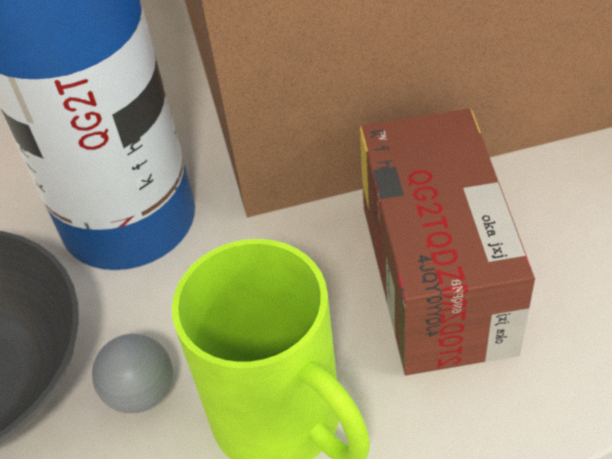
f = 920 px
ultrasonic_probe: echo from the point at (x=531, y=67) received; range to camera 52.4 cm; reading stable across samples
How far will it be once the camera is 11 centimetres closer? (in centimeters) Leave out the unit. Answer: 41.4
